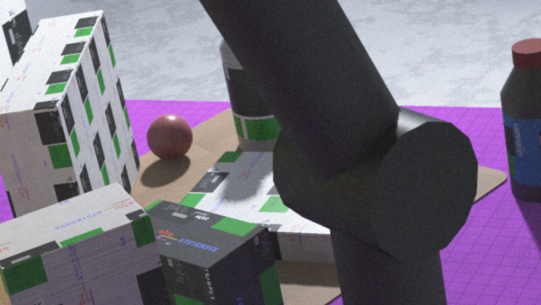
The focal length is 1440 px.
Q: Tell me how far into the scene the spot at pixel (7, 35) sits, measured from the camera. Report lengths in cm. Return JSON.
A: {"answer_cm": 276.8}
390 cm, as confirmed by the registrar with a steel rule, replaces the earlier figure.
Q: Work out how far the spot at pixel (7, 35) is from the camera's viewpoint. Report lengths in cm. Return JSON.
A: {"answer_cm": 390}
